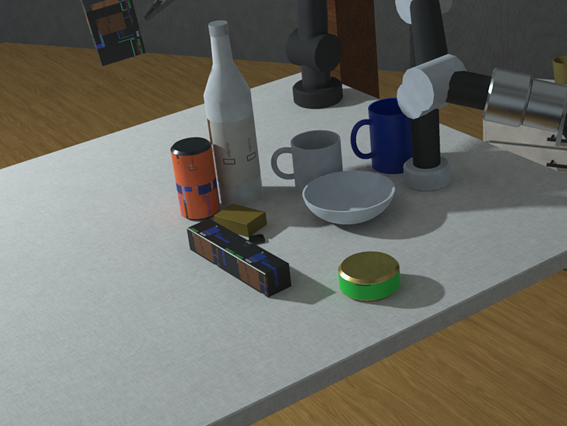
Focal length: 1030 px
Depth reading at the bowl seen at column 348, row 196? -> 5.5 ft
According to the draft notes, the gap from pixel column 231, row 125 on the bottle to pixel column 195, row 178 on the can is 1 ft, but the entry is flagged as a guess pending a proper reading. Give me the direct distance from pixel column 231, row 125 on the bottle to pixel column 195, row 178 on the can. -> 0.3 ft
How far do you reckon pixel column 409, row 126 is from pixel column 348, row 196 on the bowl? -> 0.5 ft
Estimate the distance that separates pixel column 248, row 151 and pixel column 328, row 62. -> 1.4 ft
